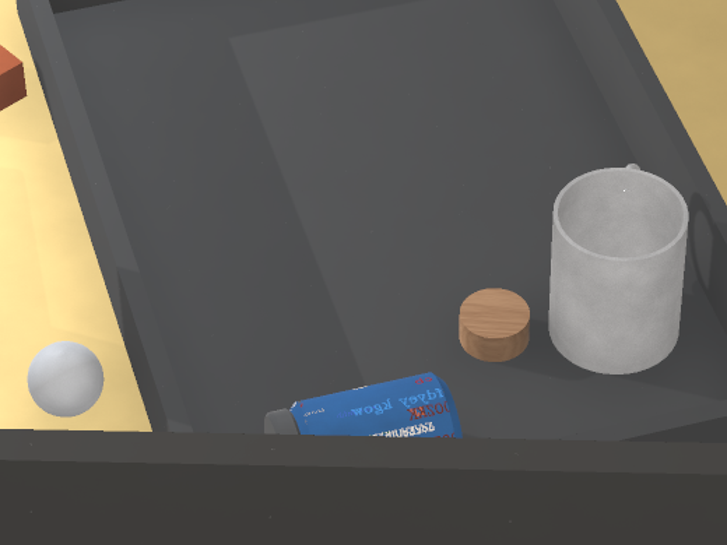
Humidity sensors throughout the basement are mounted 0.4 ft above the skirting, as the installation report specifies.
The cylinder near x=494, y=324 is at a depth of 6.6 ft.
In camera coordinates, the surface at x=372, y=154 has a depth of 7.1 ft.
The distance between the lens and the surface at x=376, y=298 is 6.8 ft.
